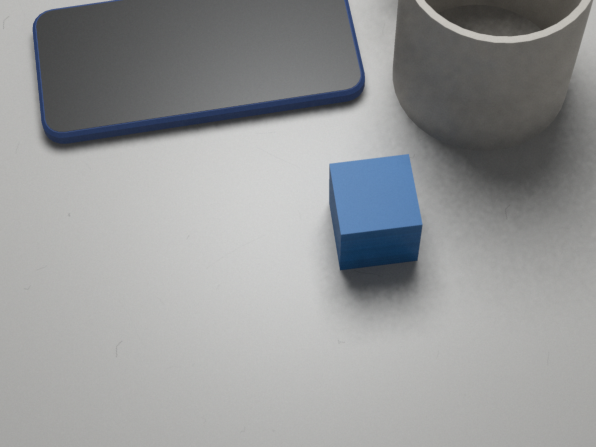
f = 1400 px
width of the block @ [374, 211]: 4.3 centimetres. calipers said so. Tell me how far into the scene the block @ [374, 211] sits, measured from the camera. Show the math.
True size ≈ 4.3 cm (given)
Edge pixels: (331, 217), (419, 206)
Apparent size = √((419 - 331)² + (217 - 206)²) = 89 px
Distance from the camera = focal length · true size / apparent size = 1400 · 4.3 / 89 = 67.6 cm
